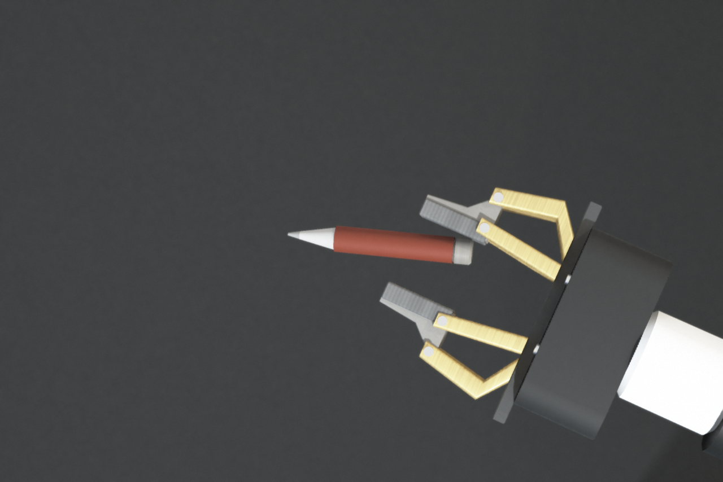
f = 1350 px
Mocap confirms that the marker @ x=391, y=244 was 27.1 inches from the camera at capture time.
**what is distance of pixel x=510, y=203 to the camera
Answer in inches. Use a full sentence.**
Pixel x=510, y=203 has a depth from the camera of 26.6 inches.

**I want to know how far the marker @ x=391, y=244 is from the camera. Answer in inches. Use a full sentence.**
Seen from the camera, the marker @ x=391, y=244 lies at a depth of 27.1 inches.

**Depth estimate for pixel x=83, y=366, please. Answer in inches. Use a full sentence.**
The range from the camera to pixel x=83, y=366 is 76.2 inches.

